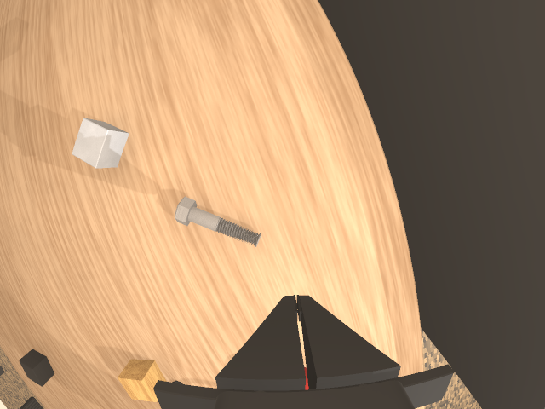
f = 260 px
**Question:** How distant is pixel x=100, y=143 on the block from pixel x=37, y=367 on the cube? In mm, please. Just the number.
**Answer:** 493

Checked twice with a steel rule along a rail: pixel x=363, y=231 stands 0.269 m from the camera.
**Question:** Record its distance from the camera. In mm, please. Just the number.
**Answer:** 269

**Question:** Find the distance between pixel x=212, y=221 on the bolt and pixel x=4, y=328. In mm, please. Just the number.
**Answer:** 652

